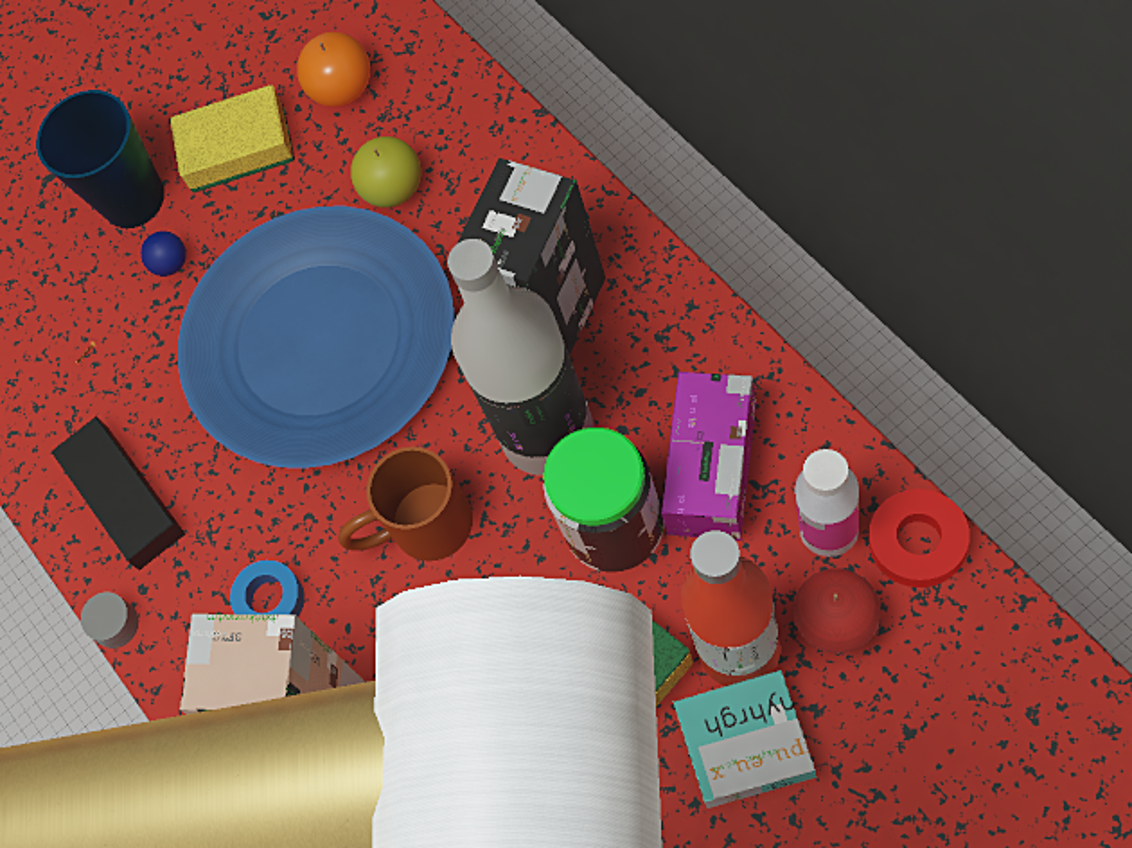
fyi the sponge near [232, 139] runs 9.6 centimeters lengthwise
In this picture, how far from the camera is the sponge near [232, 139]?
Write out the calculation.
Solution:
True size = 9.6 cm, as given
Edges: (176, 156), (286, 122)
Size in pixels = sqrt((286 - 176)^2 + (156 - 122)^2) = 115 px
Focal length ≈ 1750 px
Depth = focal length * true size / size in pixels = 1750 * 9.6 / 115 = 146.1 cm
